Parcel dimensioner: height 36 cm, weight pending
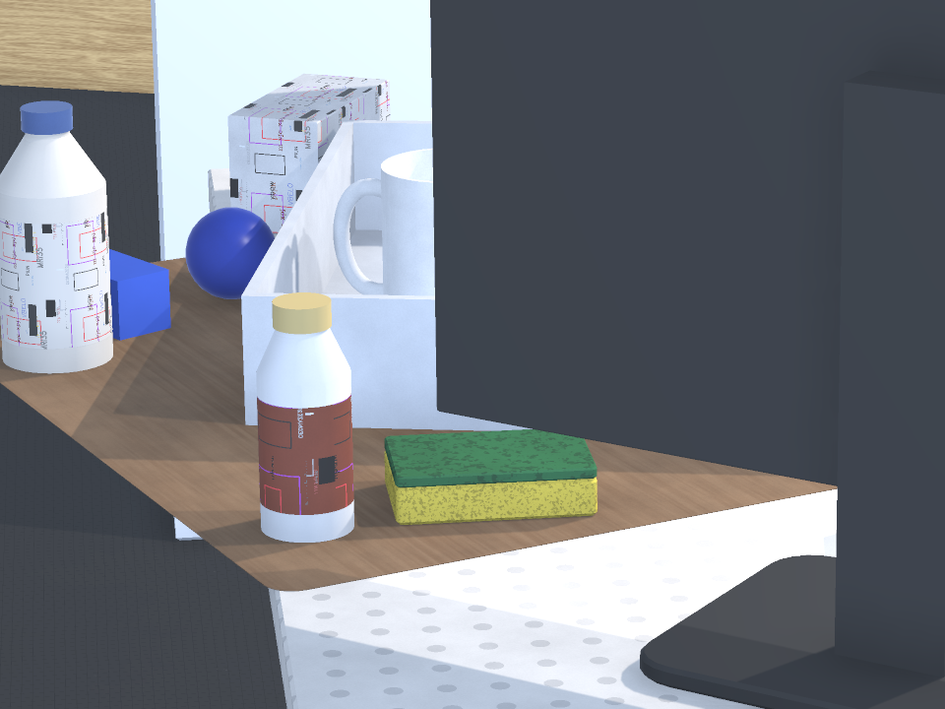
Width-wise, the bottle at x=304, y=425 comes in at 5 cm.
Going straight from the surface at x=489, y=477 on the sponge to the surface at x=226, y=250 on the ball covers 42 cm.
